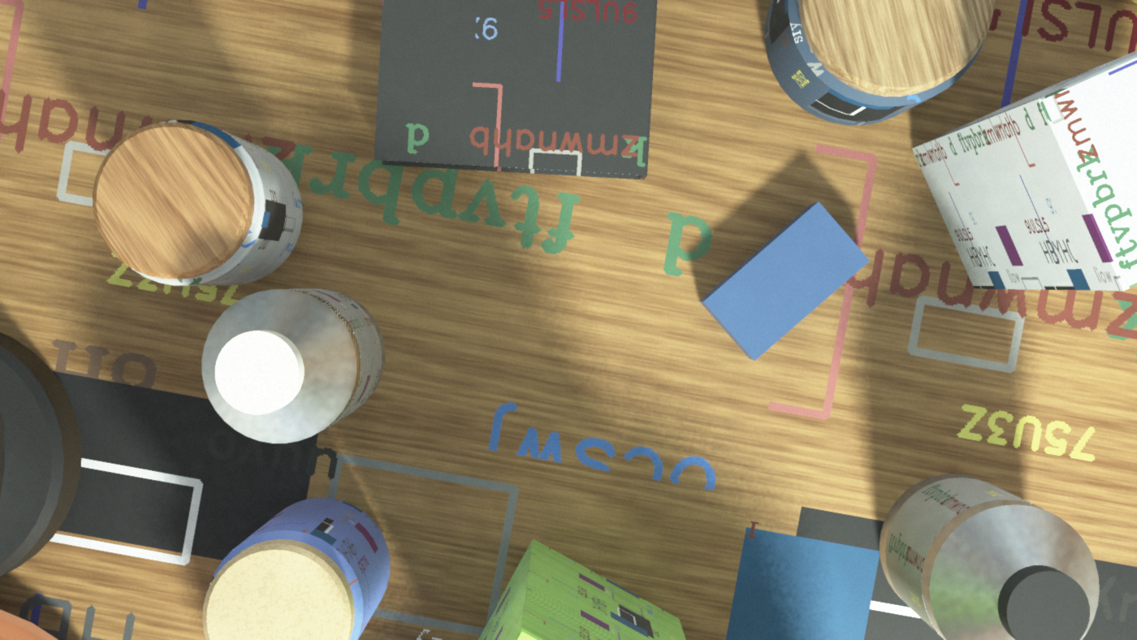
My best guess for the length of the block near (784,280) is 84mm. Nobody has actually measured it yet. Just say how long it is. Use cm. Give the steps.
Distance ≈ 73.4 cm
Opposite edges: (726, 331), (843, 230)
Apparent size = √((843 - 726)² + (331 - 230)²) = 155 px
Focal length ≈ 1690 px
Actual size = distance × apparent size / focal length = 73.4 × 155 / 1690 = 6.7 cm
